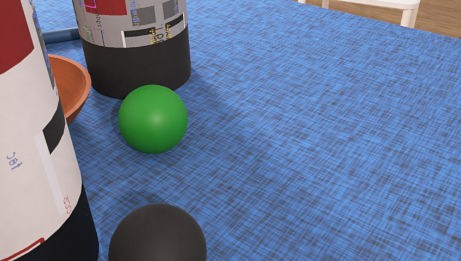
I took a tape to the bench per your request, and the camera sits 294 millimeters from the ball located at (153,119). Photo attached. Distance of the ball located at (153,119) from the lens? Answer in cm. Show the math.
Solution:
Distance from the camera ≈ 29.4 cm (given)
So the depth is 29.4 cm.
